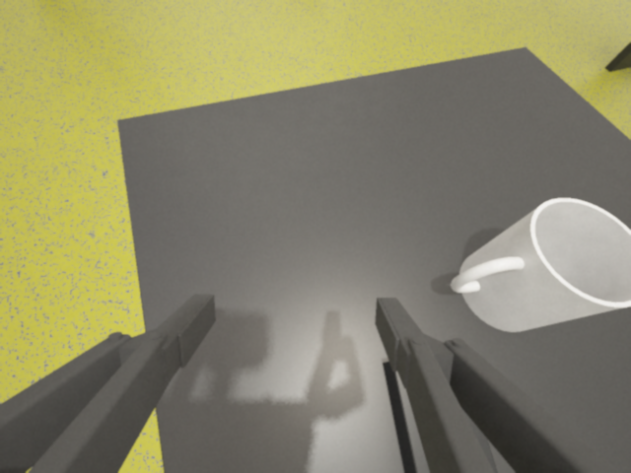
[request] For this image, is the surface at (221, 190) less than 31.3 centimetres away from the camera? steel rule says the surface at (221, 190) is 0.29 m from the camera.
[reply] Yep
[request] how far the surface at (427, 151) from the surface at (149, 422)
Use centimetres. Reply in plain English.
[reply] In the real scene, the surface at (427, 151) and the surface at (149, 422) are separated by 78.7 centimetres, point to point.
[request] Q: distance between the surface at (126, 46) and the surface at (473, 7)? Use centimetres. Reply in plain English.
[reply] A straight line from the surface at (126, 46) to the surface at (473, 7) would be 184.5 centimetres long.
